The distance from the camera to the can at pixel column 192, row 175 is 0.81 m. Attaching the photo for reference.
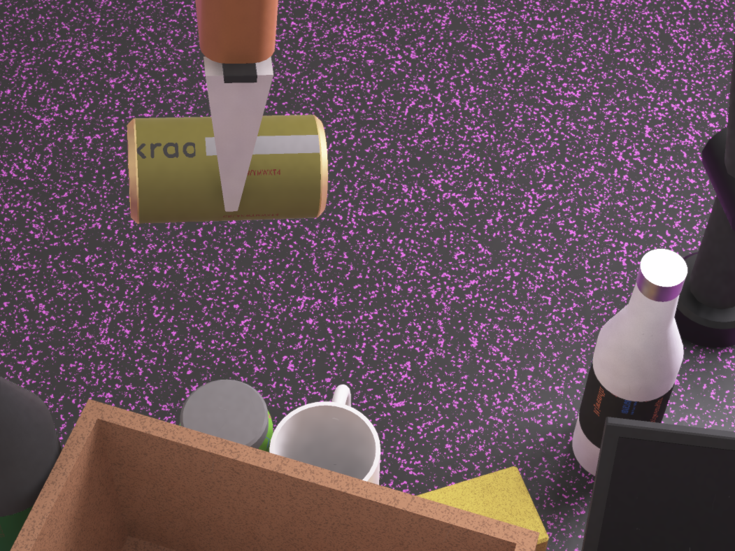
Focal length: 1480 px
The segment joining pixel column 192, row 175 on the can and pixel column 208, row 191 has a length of 0.012 m.
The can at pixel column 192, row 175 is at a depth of 0.81 m.
